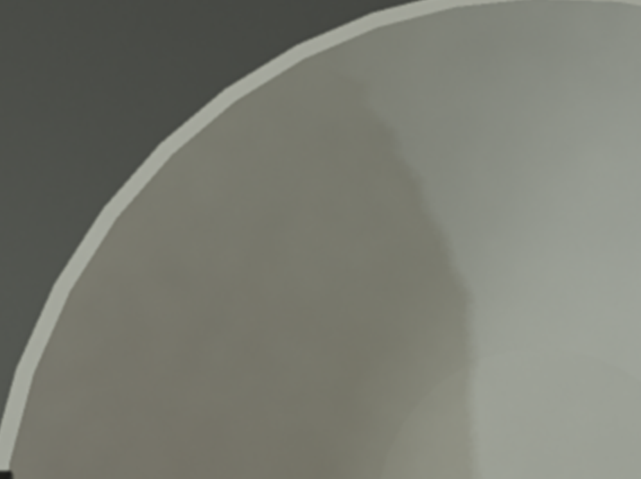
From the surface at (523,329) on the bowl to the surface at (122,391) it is 81 mm.
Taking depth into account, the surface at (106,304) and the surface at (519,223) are 83 mm apart.
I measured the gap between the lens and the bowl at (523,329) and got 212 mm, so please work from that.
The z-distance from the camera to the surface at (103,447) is 183 mm.
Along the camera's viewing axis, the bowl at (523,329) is 212 mm out.
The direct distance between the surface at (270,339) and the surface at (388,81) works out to 57 mm.
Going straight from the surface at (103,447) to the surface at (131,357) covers 16 mm.
